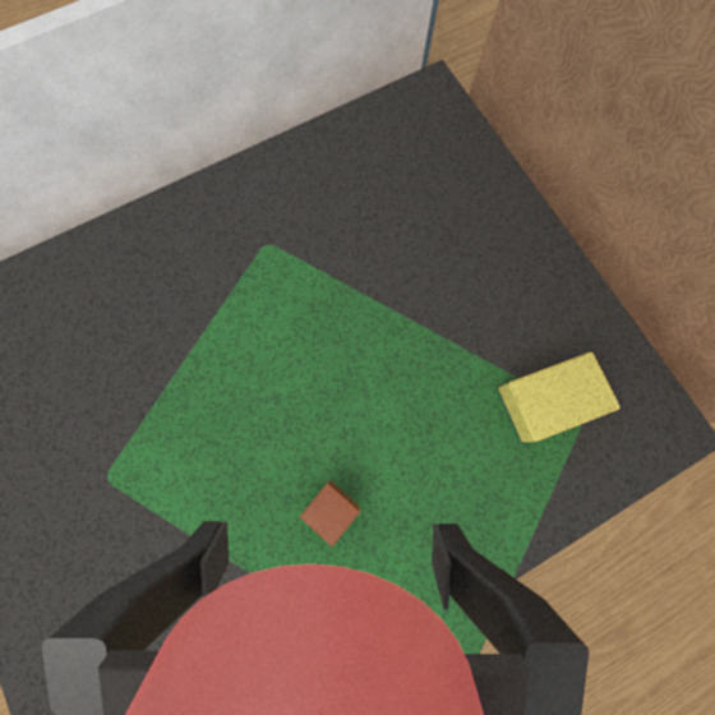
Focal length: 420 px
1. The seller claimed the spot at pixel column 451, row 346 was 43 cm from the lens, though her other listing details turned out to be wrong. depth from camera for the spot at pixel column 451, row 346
50.1 cm
